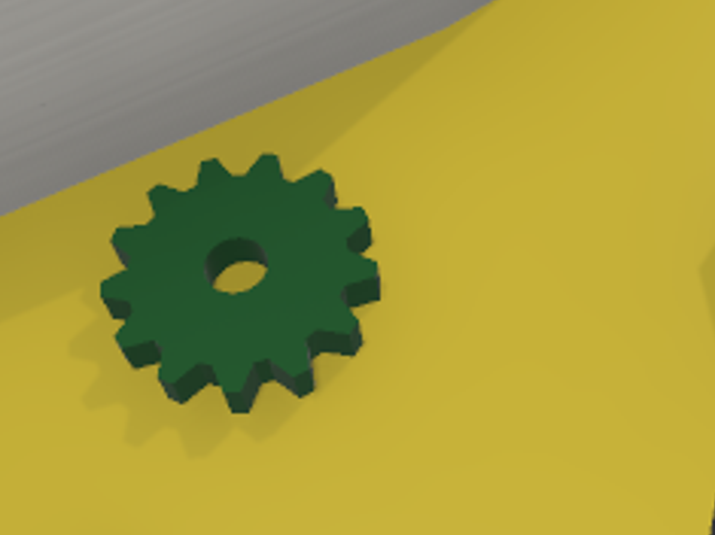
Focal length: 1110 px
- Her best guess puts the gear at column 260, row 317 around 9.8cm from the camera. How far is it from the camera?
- Measured from the camera, the gear at column 260, row 317 is 17.2cm away.
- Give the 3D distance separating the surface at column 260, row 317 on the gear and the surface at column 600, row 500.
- The Euclidean distance from the surface at column 260, row 317 on the gear to the surface at column 600, row 500 measures 5.5cm.
